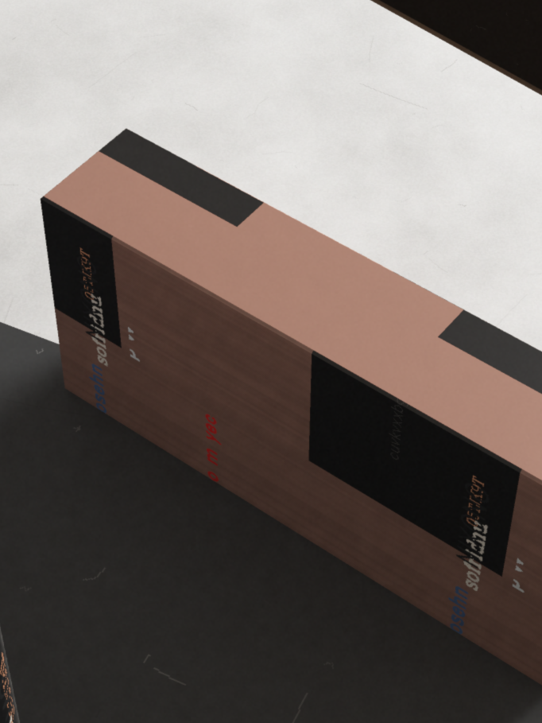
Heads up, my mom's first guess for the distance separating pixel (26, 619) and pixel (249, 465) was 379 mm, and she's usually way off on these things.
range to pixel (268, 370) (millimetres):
509
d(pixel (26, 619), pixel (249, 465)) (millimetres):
81
